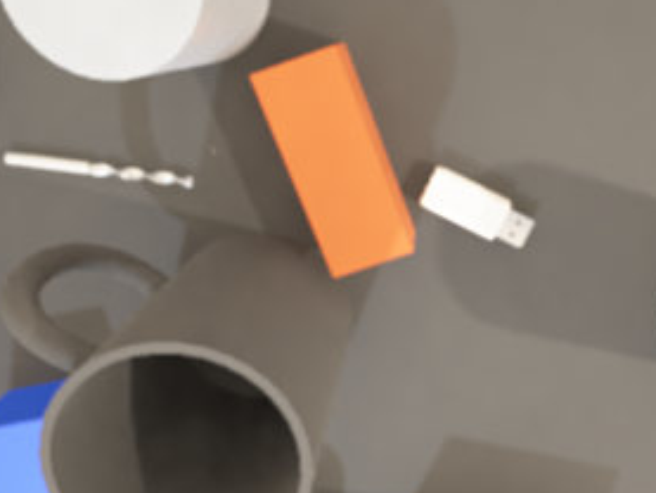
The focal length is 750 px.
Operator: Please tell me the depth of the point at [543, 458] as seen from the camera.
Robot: 32.3 centimetres
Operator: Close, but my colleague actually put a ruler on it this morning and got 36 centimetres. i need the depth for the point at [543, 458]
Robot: 36 centimetres
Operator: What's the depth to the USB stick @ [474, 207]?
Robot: 31.8 centimetres
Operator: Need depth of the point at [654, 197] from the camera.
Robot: 31.6 centimetres
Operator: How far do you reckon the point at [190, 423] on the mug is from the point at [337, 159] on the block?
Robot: 12.8 centimetres
